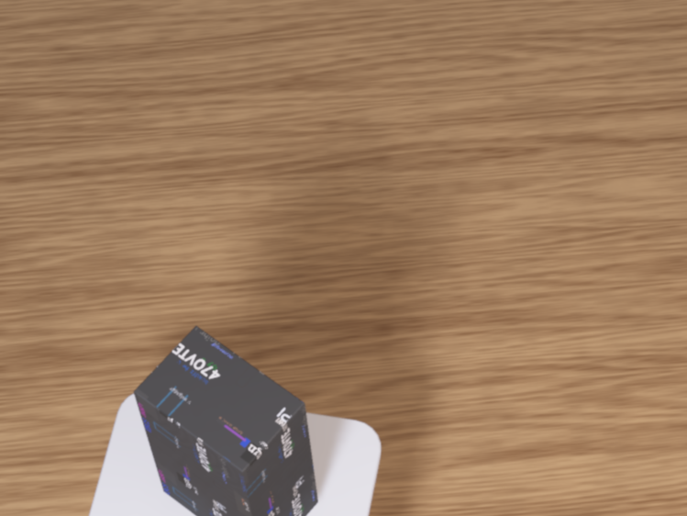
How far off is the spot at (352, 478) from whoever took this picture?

About 1.41 m.

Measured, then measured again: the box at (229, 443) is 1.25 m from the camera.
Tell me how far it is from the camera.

1.25 m.

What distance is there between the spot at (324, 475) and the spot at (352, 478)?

About 0.02 m.

